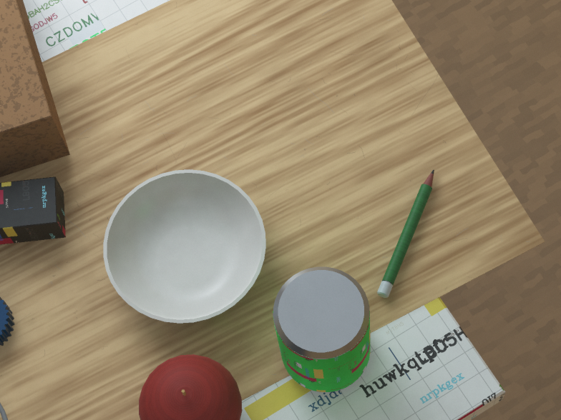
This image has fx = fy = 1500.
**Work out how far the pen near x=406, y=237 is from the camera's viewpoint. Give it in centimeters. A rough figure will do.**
127

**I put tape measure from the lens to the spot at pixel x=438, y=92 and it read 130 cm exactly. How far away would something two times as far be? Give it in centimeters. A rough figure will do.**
260

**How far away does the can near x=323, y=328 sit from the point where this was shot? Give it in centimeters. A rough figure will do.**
112

